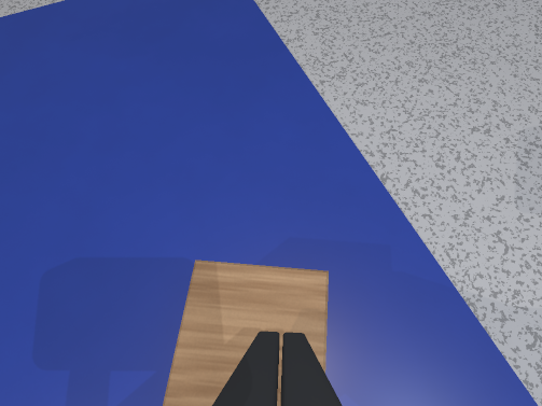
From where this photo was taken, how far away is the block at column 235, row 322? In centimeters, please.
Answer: 11.9
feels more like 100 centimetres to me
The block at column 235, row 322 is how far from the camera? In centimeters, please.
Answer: 11.9
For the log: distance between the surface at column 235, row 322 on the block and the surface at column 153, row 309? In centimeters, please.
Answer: 7.8
